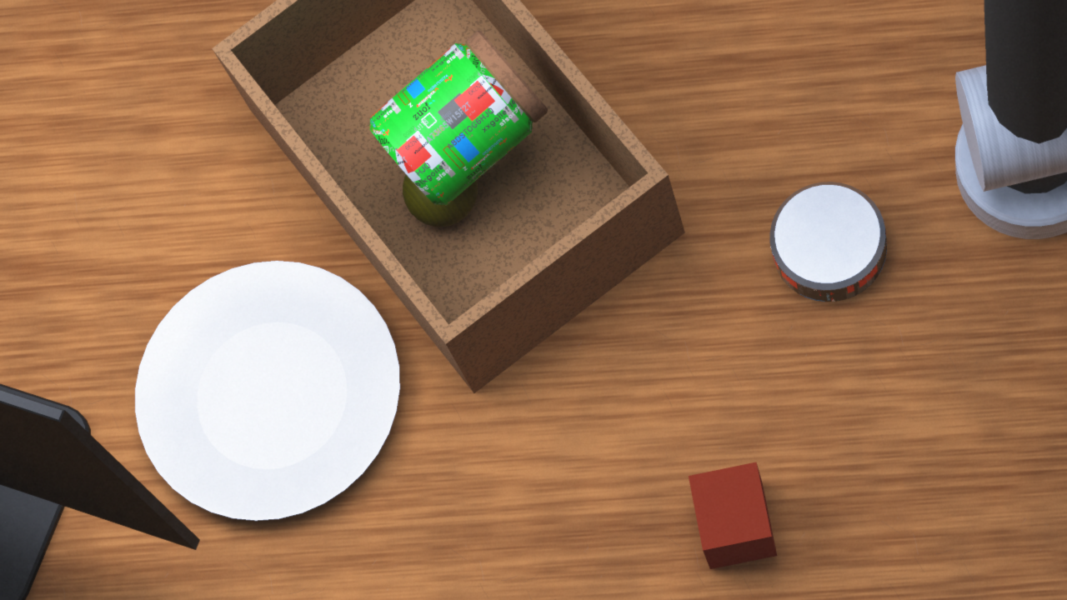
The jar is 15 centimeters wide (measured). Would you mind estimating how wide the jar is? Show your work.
Actual size = 15.0 cm, as given
No estimate is needed, so the answer is 15.0 cm.
